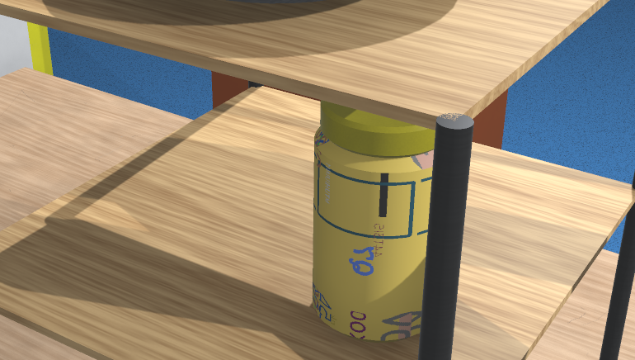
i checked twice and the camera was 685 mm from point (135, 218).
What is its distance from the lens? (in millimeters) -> 685 mm.
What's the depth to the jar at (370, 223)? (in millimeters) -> 522 mm.
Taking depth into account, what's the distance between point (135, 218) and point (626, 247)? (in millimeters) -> 367 mm.
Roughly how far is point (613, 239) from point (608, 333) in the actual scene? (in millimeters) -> 2447 mm.
